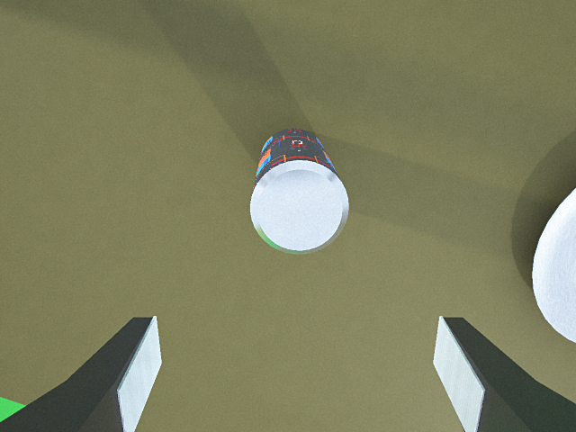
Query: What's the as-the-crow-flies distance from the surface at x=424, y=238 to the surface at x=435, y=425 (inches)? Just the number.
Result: 8.1
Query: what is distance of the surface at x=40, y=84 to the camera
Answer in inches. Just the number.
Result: 13.5
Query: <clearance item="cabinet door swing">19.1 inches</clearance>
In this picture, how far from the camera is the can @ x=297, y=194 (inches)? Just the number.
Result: 9.2
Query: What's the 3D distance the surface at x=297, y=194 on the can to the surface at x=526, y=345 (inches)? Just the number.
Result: 12.6
